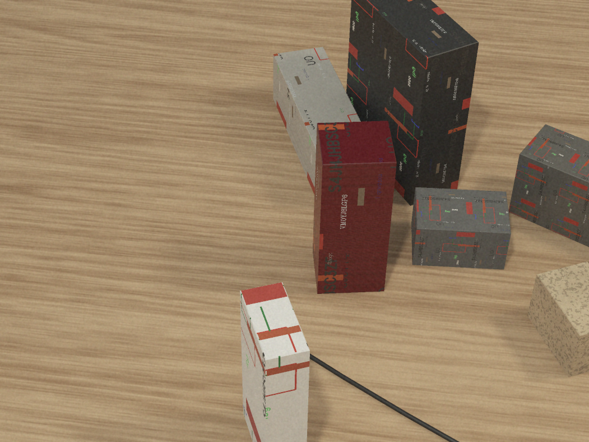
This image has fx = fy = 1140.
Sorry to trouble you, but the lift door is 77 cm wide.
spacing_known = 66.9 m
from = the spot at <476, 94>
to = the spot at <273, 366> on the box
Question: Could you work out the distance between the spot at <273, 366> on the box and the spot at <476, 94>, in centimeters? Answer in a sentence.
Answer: That 66.9 m doesn't fit this picture. I'd estimate 66.9 cm.

